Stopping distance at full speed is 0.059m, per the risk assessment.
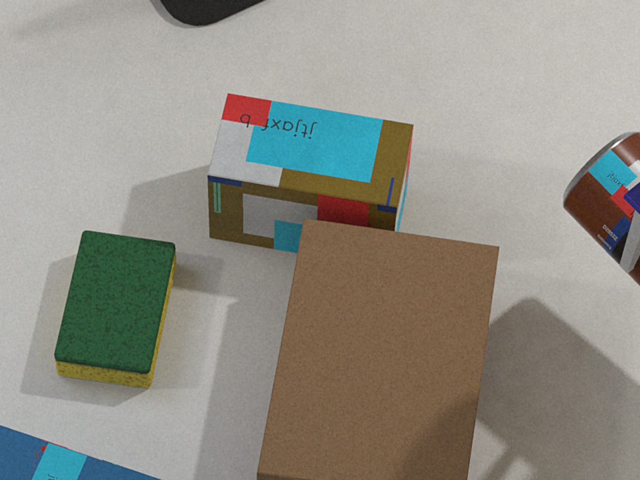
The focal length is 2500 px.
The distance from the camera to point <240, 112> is 1.6m.
